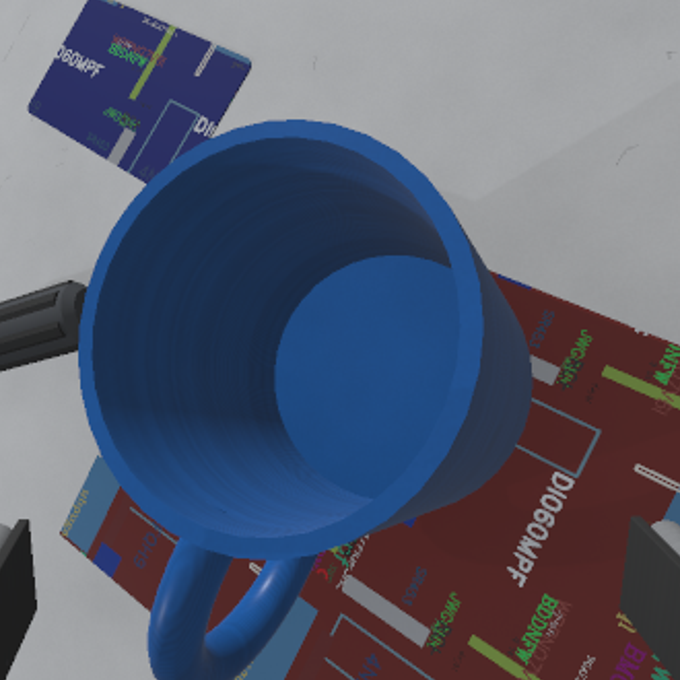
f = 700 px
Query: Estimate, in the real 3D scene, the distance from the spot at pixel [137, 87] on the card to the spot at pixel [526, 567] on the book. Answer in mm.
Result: 196 mm
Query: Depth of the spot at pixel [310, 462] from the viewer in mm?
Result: 184 mm
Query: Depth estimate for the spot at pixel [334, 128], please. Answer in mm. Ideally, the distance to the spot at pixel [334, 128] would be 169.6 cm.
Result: 107 mm
